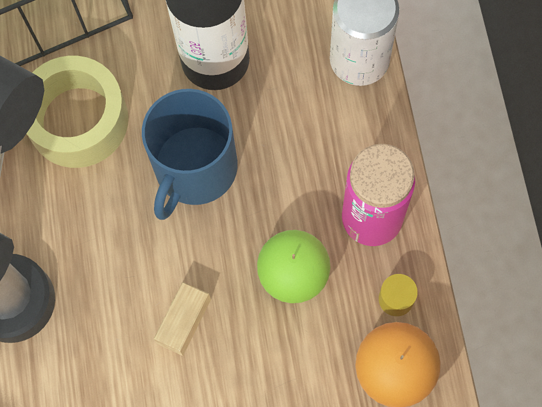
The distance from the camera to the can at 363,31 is 41.9 inches.
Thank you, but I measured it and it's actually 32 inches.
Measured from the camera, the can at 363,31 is 32 inches away.
